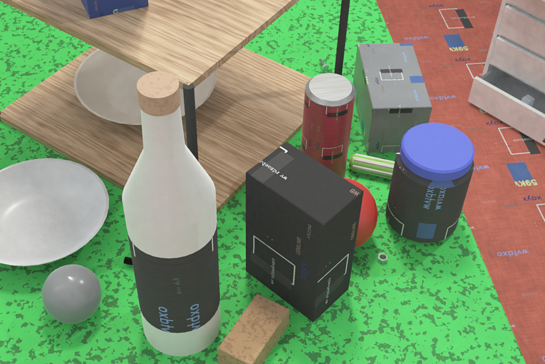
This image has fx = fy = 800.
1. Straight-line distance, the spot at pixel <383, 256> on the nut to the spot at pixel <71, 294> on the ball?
32 cm.
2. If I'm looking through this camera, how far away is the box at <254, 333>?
75 cm.
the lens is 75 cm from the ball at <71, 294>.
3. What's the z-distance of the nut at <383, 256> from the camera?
85 cm.
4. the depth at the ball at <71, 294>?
75 cm.
